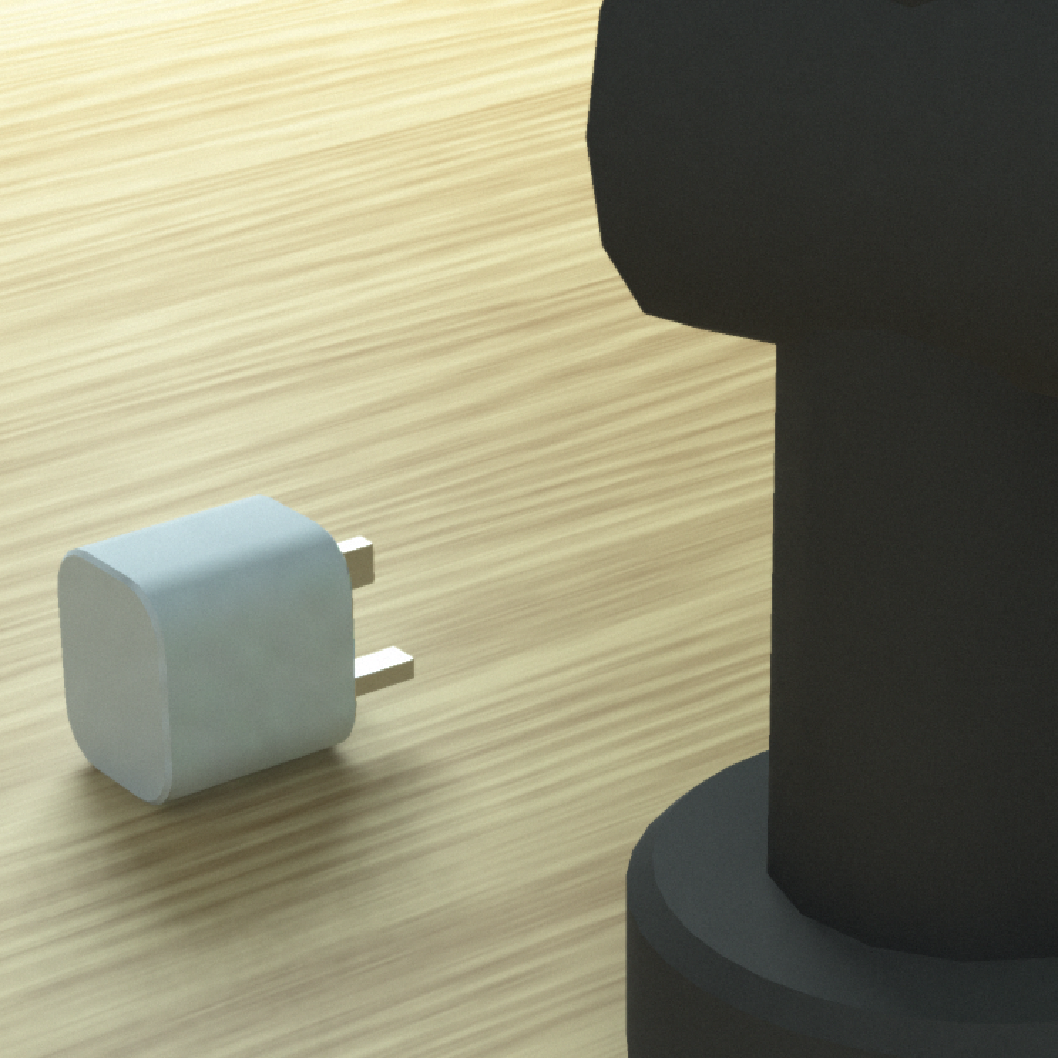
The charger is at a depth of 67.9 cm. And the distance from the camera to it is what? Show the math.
Depth ≈ 67.9 cm (your figure)
Answer: 67.9 cm
